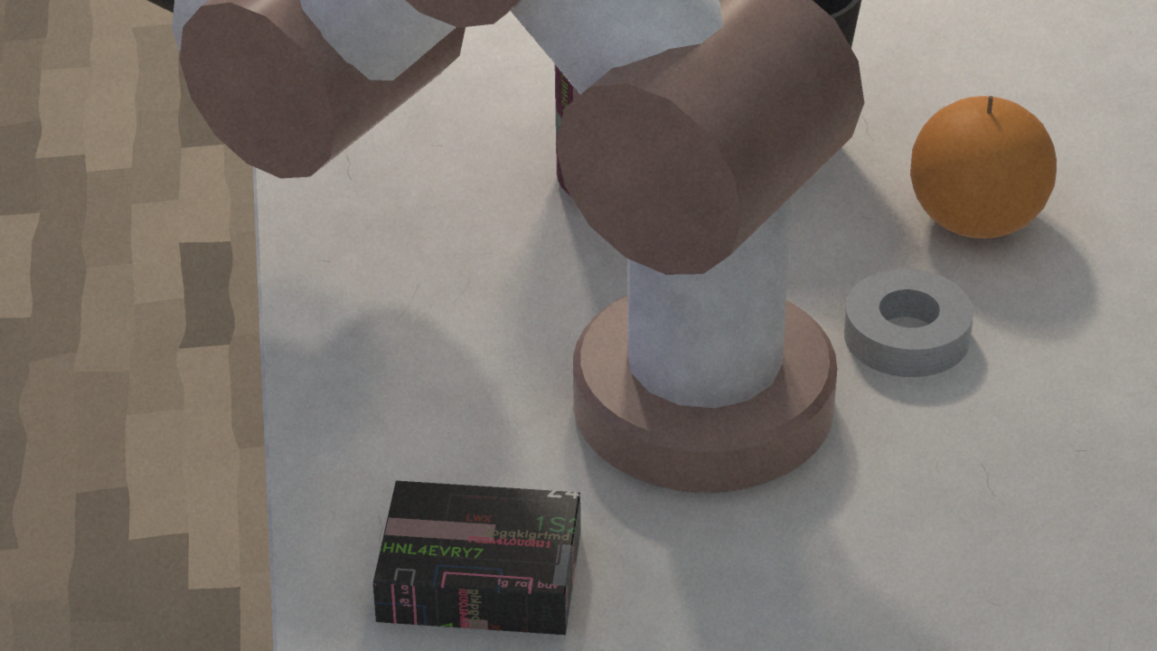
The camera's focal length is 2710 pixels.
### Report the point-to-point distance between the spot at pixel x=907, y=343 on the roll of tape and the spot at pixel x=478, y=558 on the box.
0.9 ft.

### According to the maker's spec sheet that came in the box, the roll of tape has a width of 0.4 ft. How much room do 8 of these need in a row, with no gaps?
3.2 ft.

